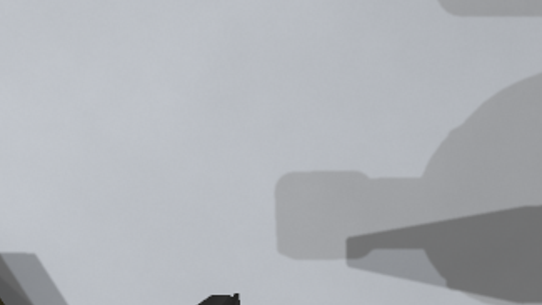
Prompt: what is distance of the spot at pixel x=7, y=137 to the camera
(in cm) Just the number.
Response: 18.4

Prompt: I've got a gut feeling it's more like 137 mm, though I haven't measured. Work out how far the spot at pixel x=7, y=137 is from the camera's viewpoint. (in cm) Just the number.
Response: 18.4

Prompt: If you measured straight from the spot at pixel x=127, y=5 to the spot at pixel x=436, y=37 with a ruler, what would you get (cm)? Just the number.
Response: 8.6

